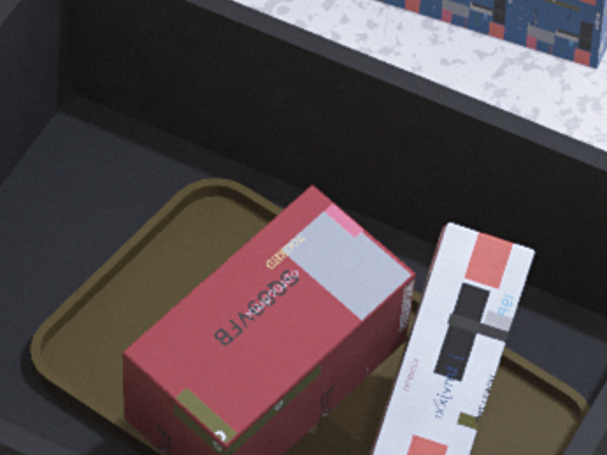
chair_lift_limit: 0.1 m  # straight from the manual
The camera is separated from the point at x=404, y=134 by 1.8 m.
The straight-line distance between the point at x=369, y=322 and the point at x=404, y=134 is 0.2 m.
